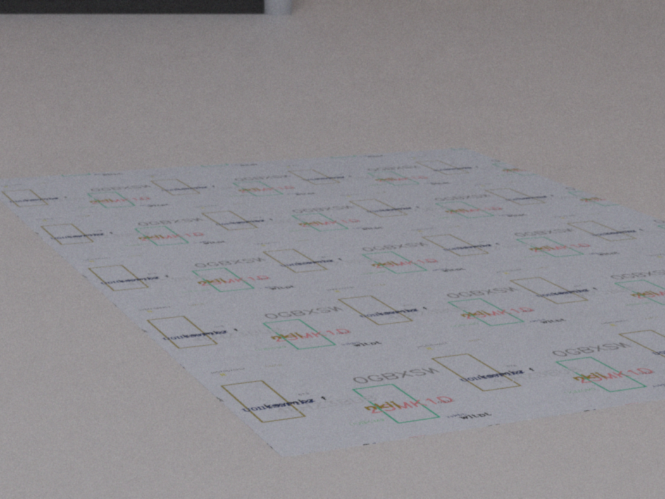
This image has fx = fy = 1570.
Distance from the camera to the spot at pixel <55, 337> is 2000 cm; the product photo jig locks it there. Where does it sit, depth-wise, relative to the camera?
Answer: I think there's been a mix-up: it looks like 41 cm, not 2000 cm.
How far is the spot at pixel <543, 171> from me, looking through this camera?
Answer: 63.3 cm
